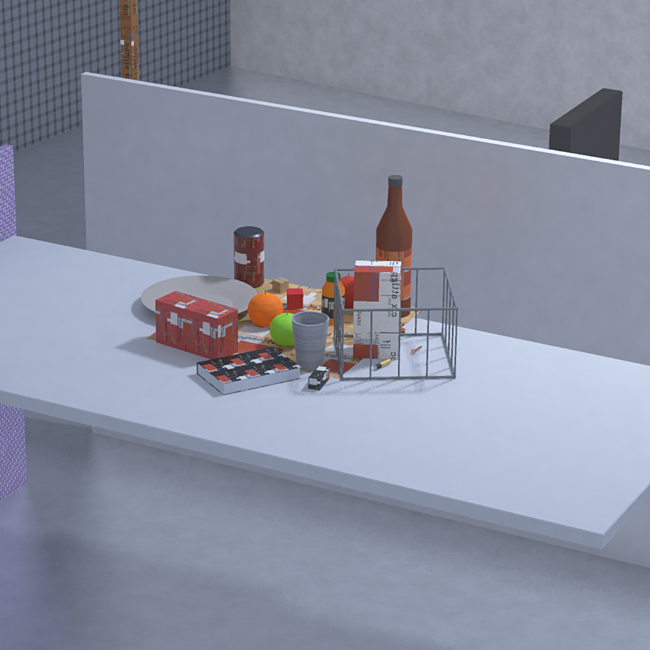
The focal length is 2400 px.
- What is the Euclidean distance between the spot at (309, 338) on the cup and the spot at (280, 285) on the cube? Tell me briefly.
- About 0.4 metres apart.
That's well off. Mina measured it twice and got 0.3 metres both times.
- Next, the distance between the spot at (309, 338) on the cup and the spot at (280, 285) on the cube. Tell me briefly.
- Straight line: 0.3 metres.
